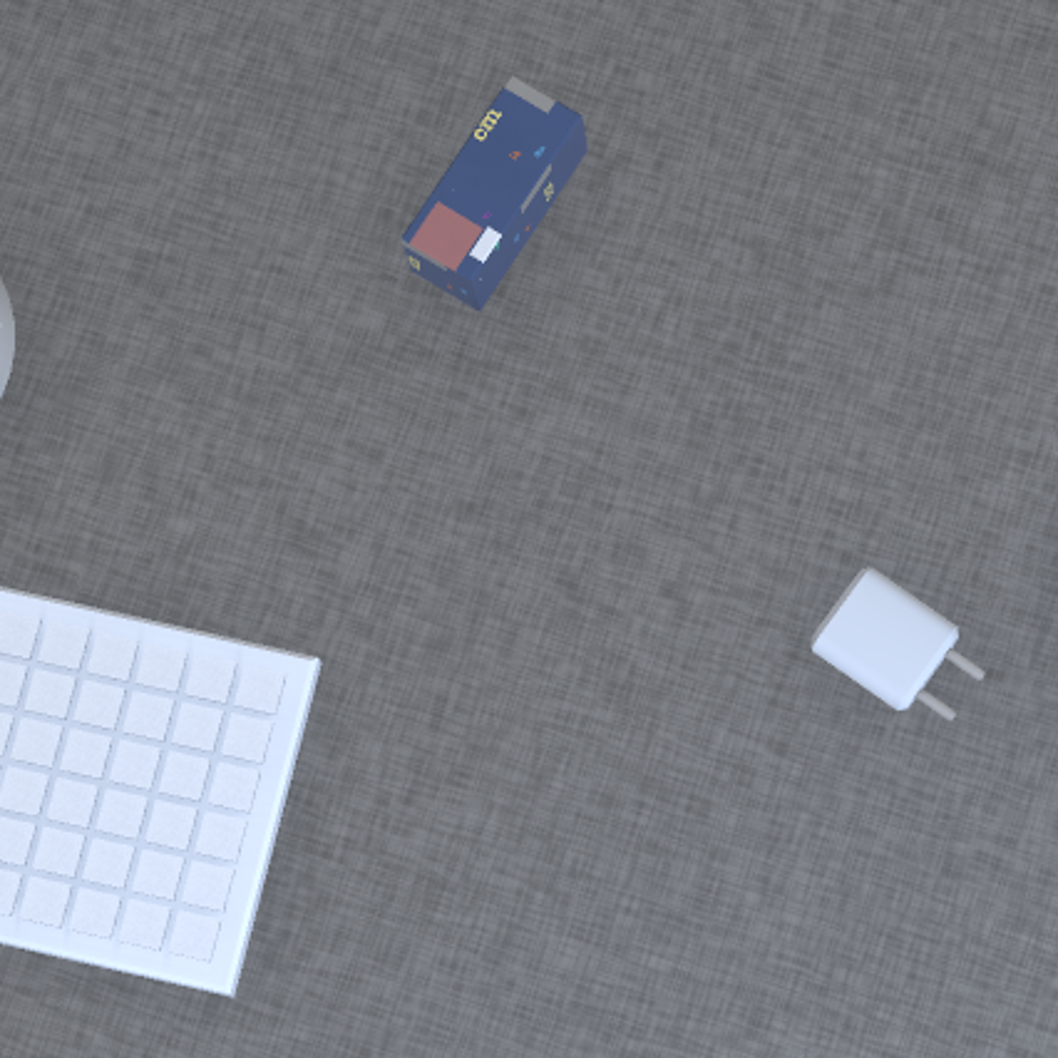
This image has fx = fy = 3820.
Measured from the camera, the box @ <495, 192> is 1.45 meters away.
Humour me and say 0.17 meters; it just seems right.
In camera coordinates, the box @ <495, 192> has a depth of 1.45 meters.
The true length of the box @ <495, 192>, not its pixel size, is 0.08 meters.
